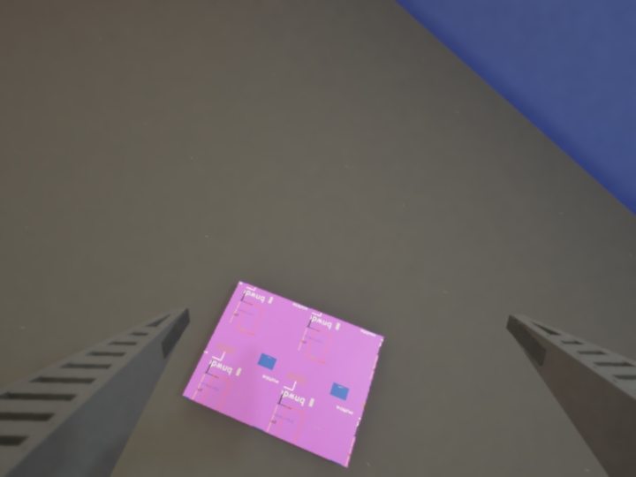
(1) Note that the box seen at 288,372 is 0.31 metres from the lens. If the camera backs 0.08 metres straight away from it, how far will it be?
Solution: That comes to 0.39 metres.
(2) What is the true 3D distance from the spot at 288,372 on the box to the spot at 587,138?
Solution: I get 0.516 metres.
